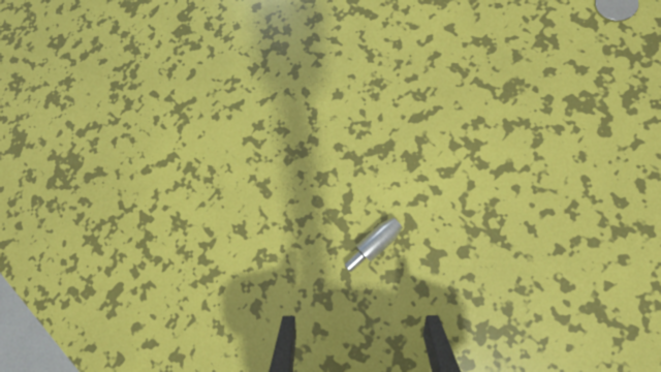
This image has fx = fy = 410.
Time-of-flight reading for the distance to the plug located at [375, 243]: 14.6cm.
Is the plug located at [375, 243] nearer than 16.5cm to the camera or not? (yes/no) Yes.
